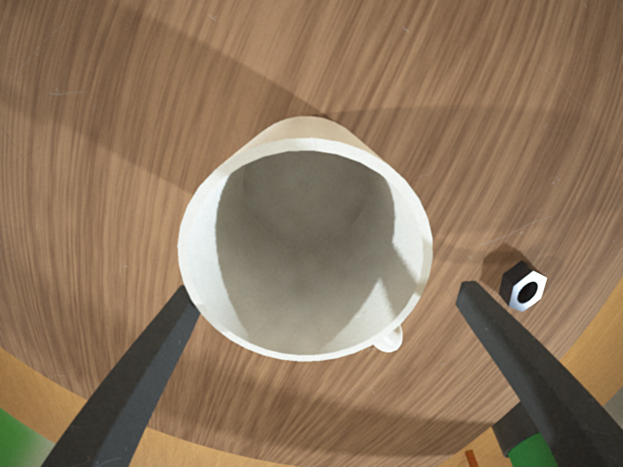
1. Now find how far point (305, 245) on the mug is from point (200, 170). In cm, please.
It comes to 7.4 cm.
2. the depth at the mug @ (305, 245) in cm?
17.8 cm from the camera.
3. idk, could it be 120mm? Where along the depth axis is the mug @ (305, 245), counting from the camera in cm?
The camera is 17.8 cm from the mug @ (305, 245).
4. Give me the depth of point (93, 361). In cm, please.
Its depth is about 24 cm.
